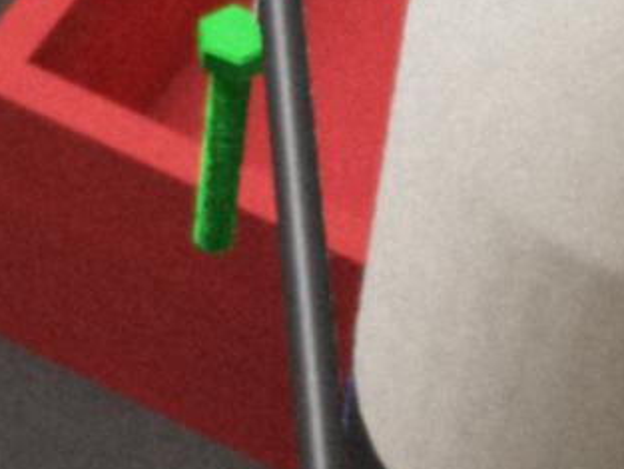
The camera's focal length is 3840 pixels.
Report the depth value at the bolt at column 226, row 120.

44.8 centimeters

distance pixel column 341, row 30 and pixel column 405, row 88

30.5 centimeters

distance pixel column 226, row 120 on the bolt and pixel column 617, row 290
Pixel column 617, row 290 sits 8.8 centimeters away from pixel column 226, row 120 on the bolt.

8.8 centimeters

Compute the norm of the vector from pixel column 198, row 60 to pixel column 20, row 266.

9.1 centimeters

